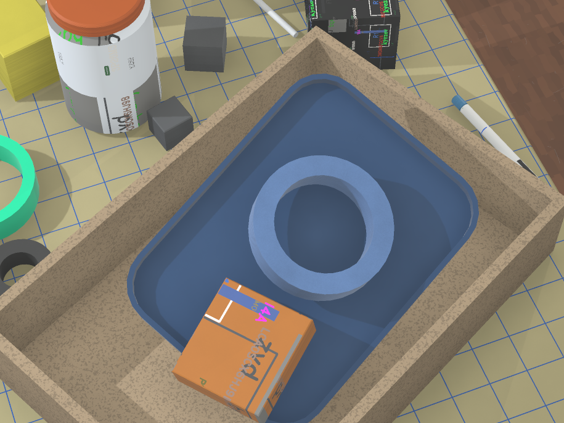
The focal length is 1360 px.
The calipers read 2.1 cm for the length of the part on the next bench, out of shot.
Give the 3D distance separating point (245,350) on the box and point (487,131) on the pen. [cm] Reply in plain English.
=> A straight line from point (245,350) on the box to point (487,131) on the pen would be 31.5 cm long.
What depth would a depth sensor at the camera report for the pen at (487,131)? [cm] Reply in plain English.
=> Relative to the camera, the pen at (487,131) sits at a depth of 115.9 cm.
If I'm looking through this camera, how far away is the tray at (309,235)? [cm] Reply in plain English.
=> The z-distance from the camera to the tray at (309,235) is 104.4 cm.
